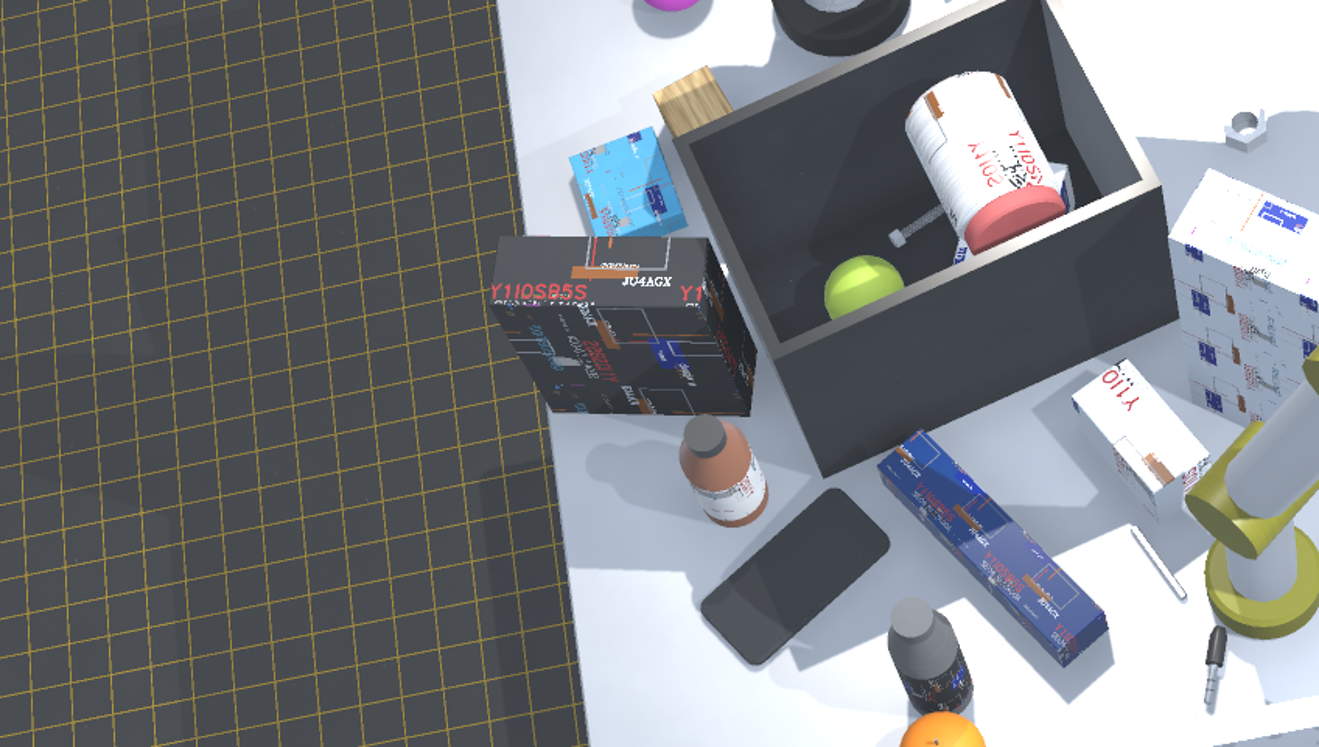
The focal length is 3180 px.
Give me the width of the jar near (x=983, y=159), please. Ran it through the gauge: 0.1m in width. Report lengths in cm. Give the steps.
Real size ≈ 10.0 cm (from the question)
There's nothing to calculate: the width is 10.0 cm.
